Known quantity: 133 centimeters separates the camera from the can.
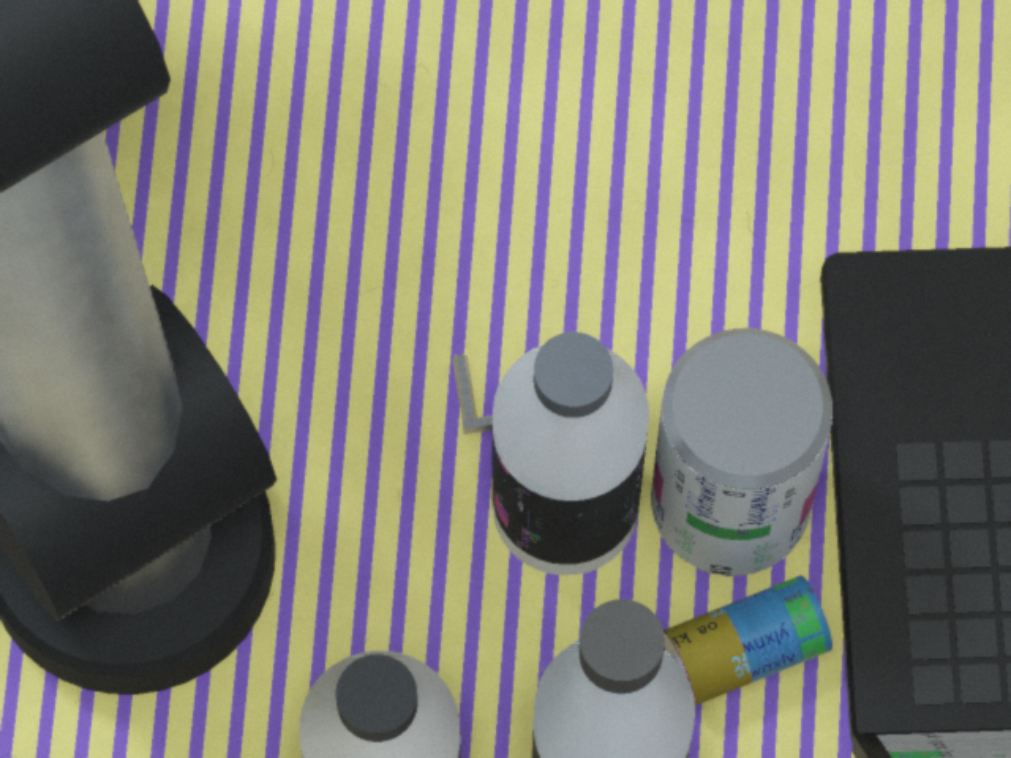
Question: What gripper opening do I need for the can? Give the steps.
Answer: Distance = 133.0 cm (given)
Endpoints: (657, 438), (821, 465)
Apparent size = √((821 − 657)² + (465 − 438)²) = 166 px
Focal length ≈ 4320 px
Real size = distance × apparent size / focal length = 133.0 × 166 / 4320 = 5.1 cm
